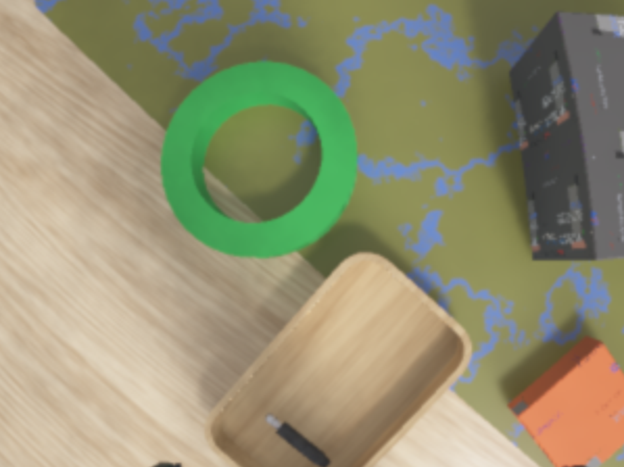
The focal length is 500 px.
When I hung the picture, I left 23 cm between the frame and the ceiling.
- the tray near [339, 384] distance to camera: 28.6 cm
